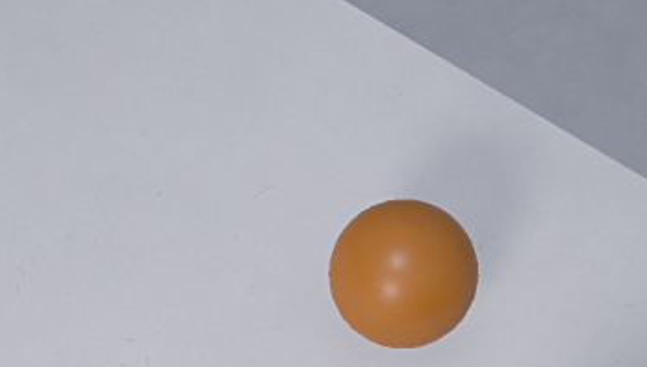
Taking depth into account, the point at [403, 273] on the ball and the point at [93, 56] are 18 centimeters apart.
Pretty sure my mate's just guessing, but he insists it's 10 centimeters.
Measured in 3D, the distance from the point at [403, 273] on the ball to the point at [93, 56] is 18 centimeters.
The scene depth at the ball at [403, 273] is 26 centimeters.
